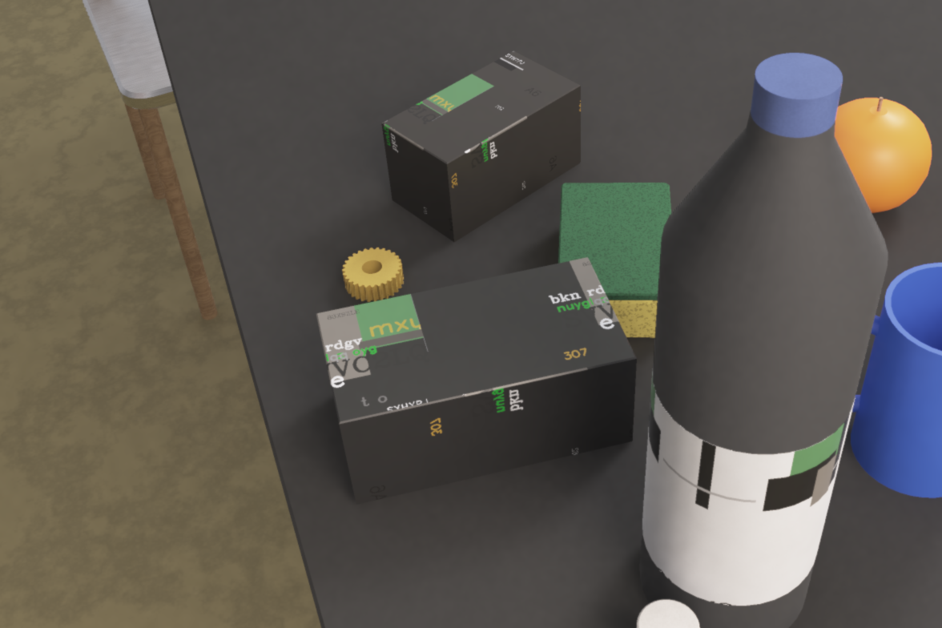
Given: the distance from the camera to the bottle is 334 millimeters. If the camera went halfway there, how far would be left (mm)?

167

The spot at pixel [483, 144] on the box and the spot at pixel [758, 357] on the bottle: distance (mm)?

293

